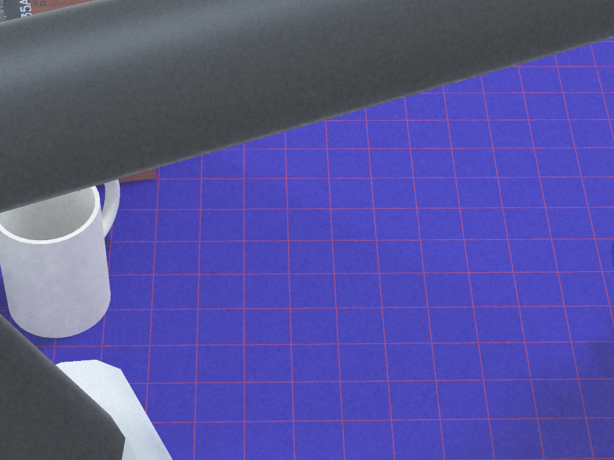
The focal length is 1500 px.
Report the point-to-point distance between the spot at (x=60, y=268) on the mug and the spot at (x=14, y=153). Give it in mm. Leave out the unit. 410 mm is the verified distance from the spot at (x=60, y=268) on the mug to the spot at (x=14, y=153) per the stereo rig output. 410
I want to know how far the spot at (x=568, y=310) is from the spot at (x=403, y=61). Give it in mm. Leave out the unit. 452
